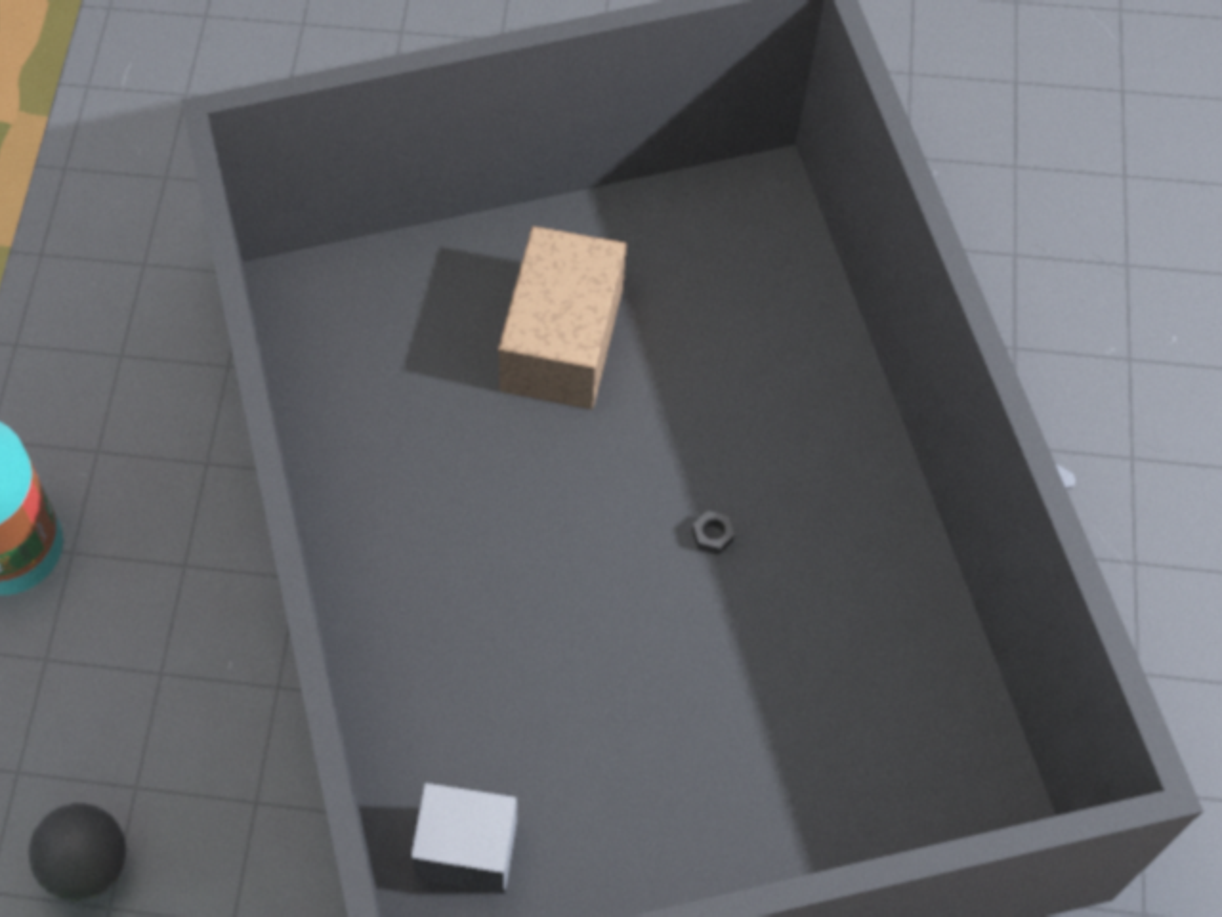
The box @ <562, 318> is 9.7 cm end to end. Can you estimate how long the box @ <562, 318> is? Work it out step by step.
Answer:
Actual size = 9.7 cm (from the question)
There's nothing to calculate: the length is 9.7 cm.
